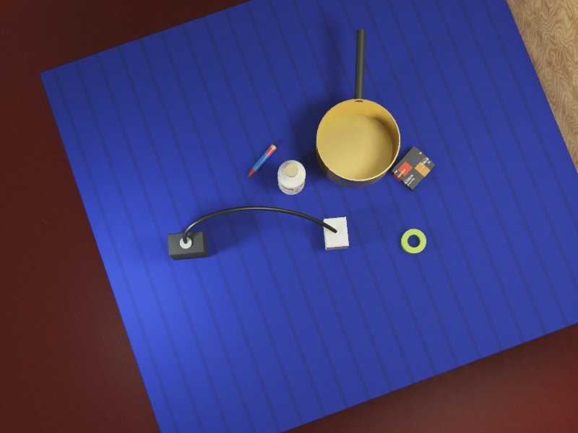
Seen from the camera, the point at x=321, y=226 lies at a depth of 7.9ft.
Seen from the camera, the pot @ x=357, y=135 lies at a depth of 8ft.
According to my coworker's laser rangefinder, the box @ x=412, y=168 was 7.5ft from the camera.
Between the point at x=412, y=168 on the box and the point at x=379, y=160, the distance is 0.3ft.
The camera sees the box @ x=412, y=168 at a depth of 7.5ft.
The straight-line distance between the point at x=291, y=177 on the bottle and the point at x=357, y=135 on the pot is 0.8ft.
